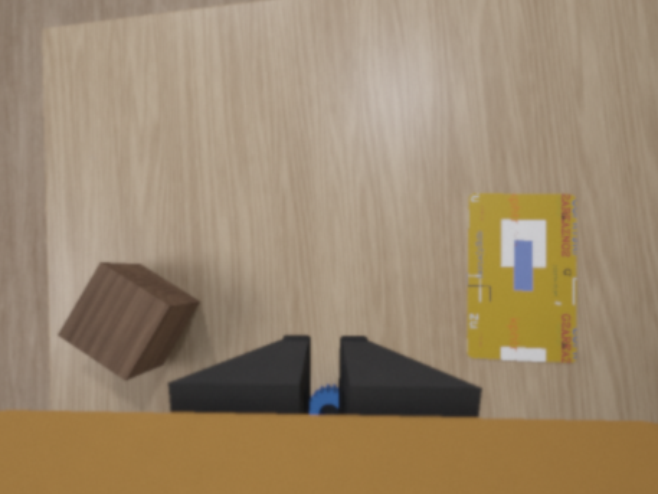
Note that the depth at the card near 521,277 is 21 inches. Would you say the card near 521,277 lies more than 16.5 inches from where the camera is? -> Yes
